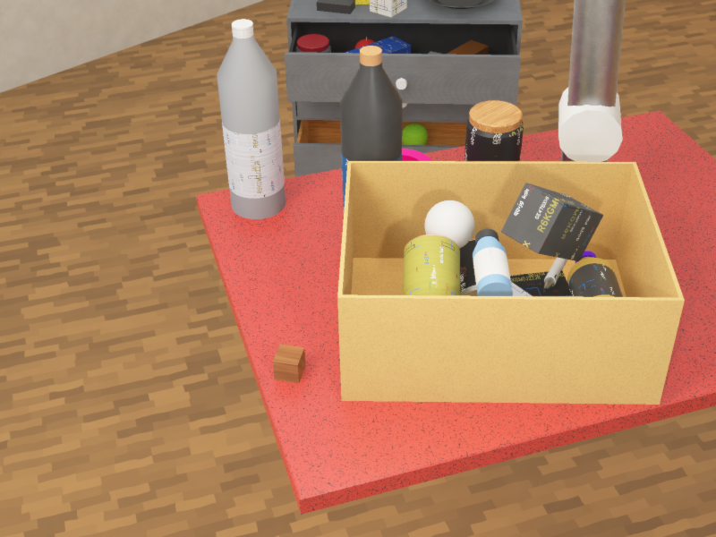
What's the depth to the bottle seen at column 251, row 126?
149 centimeters

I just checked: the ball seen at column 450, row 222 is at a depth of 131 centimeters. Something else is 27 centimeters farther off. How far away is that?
158 centimeters

